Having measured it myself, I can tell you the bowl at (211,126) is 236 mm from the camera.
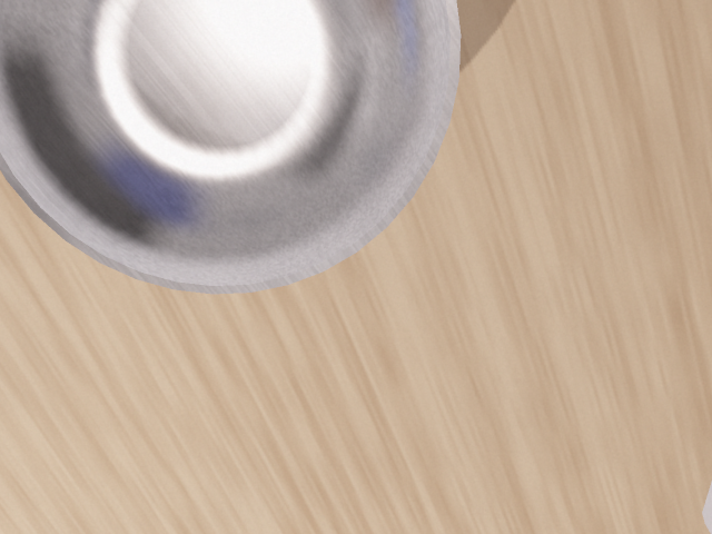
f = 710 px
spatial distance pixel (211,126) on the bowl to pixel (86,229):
54 mm
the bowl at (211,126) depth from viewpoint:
236 mm
